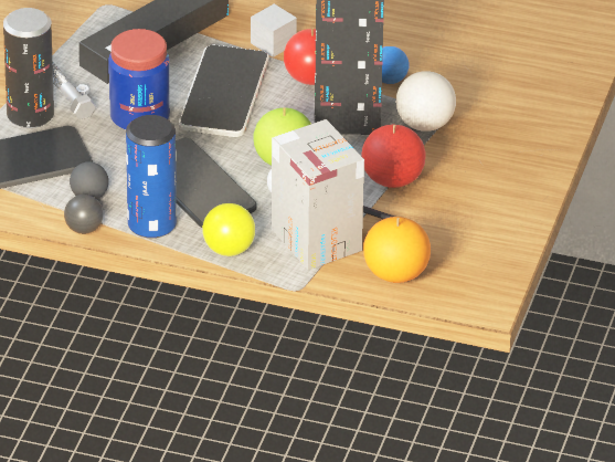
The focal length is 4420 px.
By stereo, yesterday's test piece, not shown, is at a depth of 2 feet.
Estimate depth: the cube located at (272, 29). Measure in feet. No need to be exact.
16 feet
